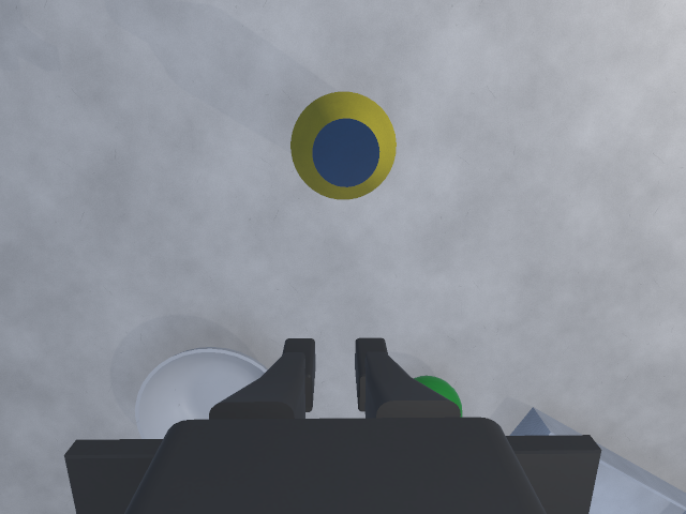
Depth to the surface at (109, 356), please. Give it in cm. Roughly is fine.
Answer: Around 41 cm.
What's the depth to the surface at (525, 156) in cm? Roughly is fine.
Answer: Around 37 cm.
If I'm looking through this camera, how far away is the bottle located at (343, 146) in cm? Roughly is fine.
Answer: Around 21 cm.
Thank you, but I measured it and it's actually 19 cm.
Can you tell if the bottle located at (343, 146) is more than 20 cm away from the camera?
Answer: Nope.
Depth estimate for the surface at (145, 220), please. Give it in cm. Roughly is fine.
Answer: Around 35 cm.
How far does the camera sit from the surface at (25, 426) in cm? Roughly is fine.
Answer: Around 39 cm.
